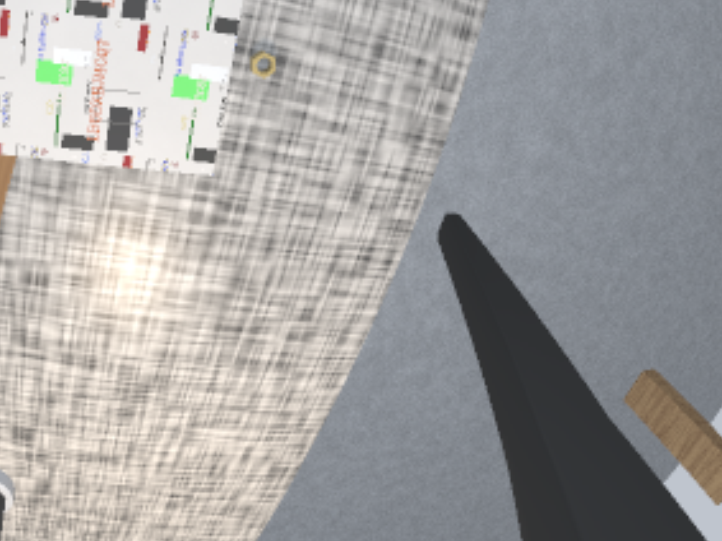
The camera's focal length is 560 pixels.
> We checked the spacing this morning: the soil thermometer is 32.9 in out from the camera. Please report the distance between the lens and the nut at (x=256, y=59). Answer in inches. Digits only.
13.7
